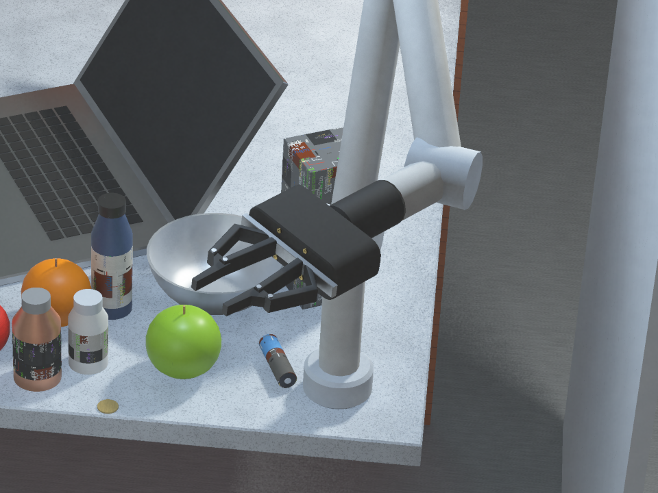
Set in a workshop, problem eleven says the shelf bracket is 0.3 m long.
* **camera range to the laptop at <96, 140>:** 3.14 m
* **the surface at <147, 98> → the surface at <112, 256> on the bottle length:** 0.34 m
